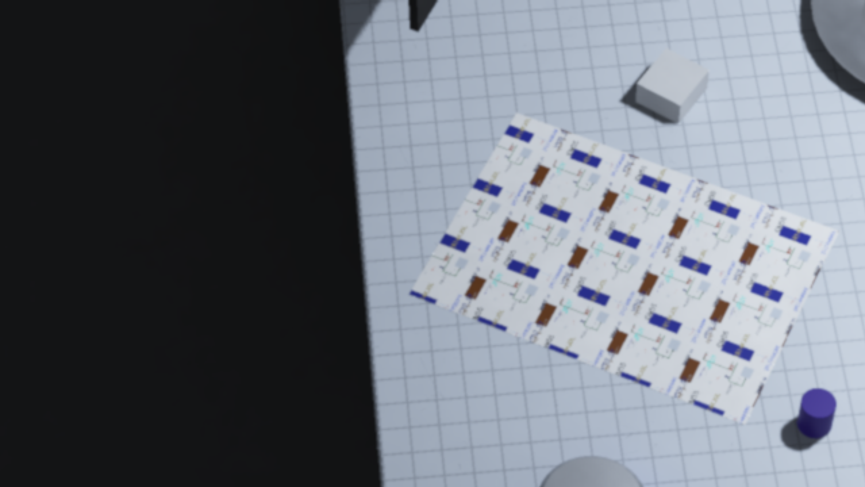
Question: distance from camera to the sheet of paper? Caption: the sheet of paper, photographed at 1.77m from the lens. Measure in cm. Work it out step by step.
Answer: Depth = 177.0 cm (as stated)
So the depth is 177.0 cm.
